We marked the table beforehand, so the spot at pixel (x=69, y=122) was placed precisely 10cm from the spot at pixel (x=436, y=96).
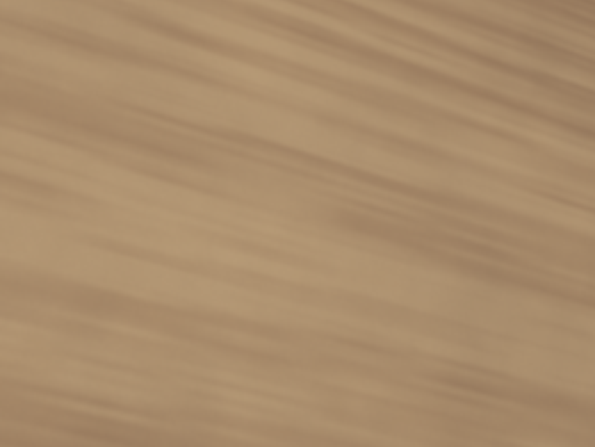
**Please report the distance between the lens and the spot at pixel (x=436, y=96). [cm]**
23.2

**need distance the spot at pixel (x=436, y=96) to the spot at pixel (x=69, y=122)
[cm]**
10

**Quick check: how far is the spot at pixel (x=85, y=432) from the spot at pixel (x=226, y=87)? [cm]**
9.2

